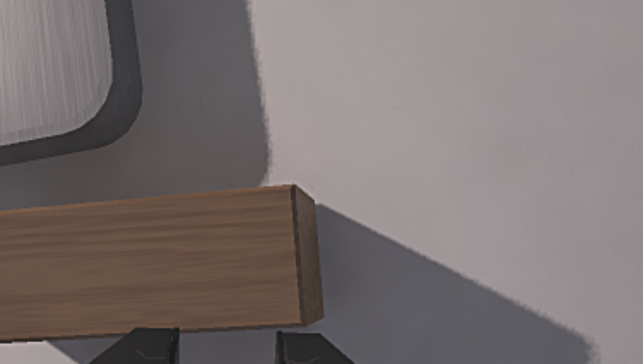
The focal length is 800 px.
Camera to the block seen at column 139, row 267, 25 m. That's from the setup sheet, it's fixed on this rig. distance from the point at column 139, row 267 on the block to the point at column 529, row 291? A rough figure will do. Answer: 14cm
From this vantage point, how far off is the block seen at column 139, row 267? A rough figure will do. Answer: That 25 m doesn't fit this picture. I'd estimate 25cm.
